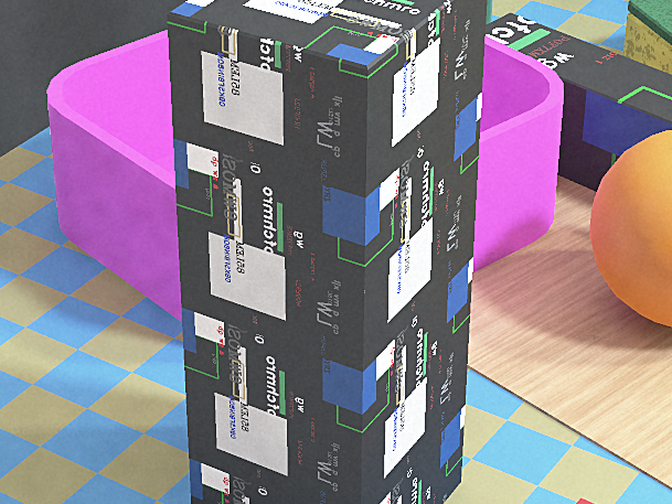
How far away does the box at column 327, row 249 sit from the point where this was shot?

53.9 cm

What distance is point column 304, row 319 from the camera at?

55.7 cm

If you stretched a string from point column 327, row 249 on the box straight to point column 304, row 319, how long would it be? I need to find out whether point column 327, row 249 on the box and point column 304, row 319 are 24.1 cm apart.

2.9 cm

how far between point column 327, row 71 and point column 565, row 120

33 cm

